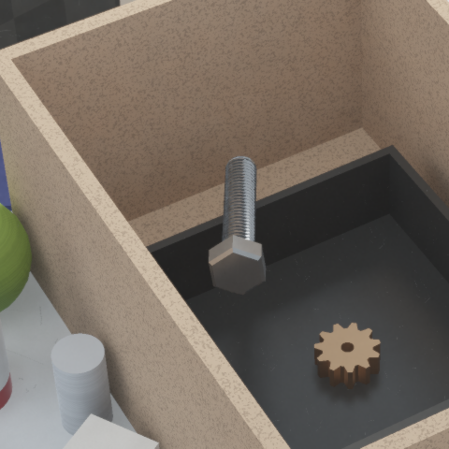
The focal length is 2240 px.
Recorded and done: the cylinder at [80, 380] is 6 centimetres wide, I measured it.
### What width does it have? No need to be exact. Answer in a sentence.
In reality, the cylinder at [80, 380] is 6 centimetres wide.

